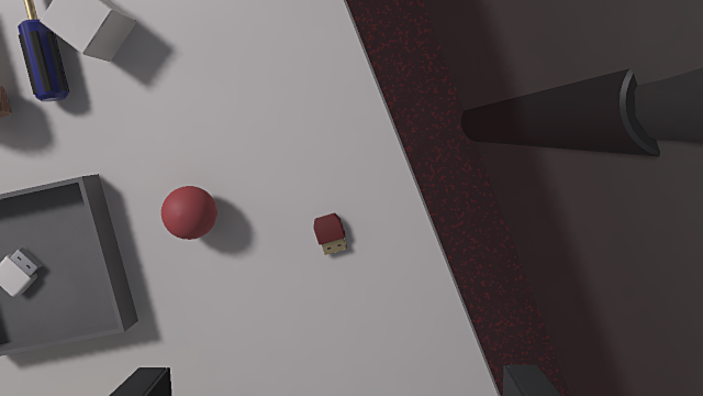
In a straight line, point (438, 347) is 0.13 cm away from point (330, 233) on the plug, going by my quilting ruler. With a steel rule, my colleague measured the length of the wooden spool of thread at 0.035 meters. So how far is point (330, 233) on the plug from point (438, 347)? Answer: I think there's been a mix-up: it looks like 0.134 meters, not 0.13 cm.
